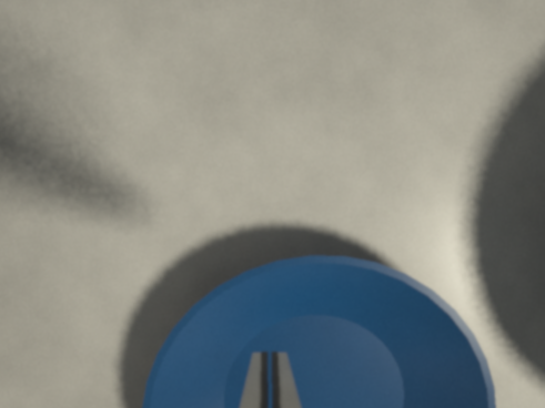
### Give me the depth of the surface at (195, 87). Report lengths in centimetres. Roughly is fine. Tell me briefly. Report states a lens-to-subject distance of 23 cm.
The depth is 23 cm.

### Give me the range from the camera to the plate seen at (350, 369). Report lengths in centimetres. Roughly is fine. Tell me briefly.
25 cm.

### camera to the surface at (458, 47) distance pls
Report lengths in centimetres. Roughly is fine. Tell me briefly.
The depth is 23 cm.

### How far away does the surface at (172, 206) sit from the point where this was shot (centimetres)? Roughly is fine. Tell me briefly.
The depth is 24 cm.

